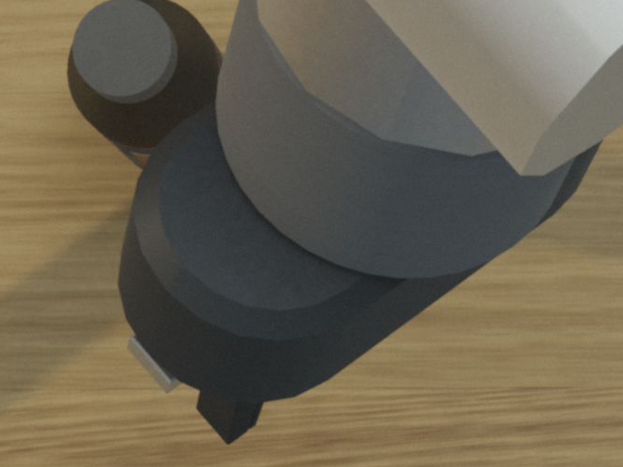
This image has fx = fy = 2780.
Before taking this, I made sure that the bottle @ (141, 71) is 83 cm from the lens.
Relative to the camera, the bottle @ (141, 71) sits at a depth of 83 cm.
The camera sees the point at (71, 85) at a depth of 86.5 cm.
